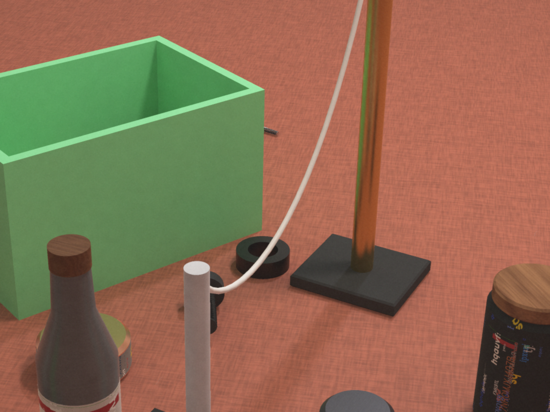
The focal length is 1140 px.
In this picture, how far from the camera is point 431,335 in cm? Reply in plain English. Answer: Point 431,335 sits about 110.5 centimeters away.
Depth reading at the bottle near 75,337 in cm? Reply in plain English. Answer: Depth: 80.2 centimeters.
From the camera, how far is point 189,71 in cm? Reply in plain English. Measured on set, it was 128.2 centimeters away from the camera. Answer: The depth is 128.2 centimeters.
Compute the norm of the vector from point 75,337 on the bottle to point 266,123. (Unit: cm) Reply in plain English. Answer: Straight line: 76.9 centimeters.
